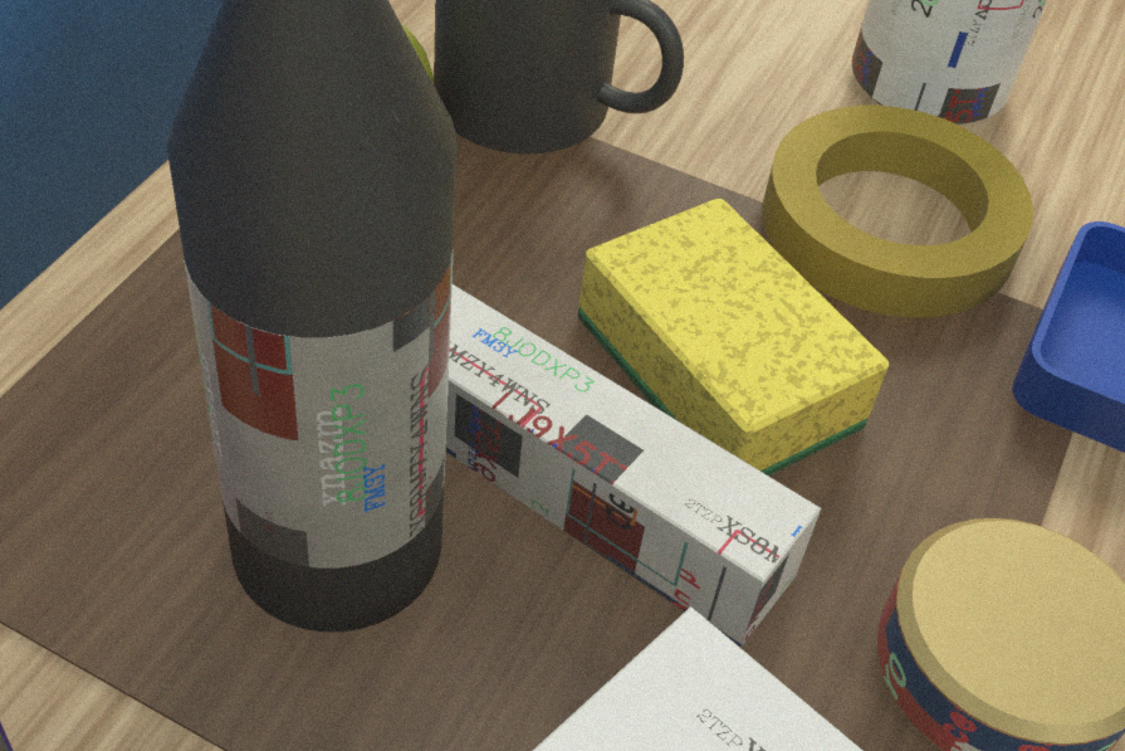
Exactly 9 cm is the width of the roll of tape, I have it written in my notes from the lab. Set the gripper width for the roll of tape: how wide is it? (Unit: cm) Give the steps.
Real size ≈ 9.0 cm (from the question)
Answer: 9.0 cm
